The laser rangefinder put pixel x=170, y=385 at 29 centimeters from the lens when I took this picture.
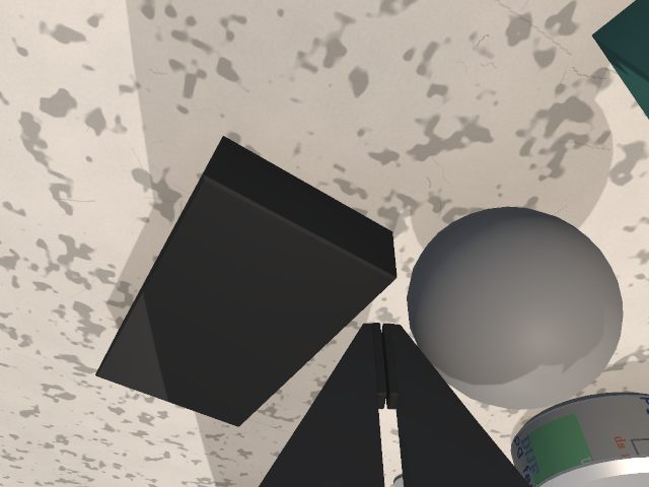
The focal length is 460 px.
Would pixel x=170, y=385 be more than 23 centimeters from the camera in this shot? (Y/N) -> Y
